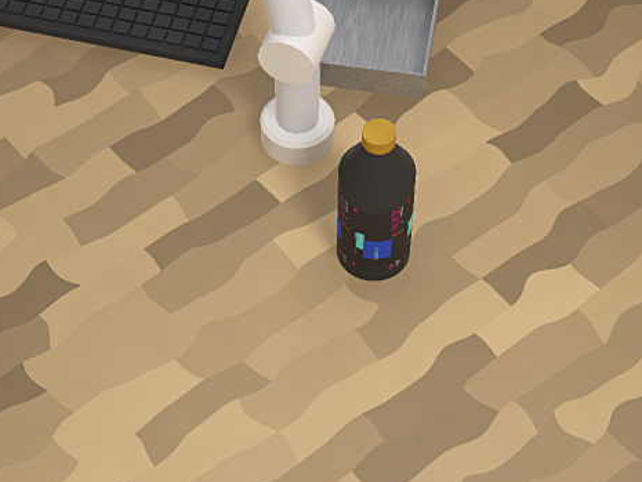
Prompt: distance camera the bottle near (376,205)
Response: 1.56 m.

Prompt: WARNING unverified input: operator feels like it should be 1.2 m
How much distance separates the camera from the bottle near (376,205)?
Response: 1.56 m.

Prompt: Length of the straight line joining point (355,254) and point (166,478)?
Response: 0.27 m.

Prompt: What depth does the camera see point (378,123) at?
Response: 1.54 m.

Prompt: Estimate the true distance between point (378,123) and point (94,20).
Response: 0.42 m.

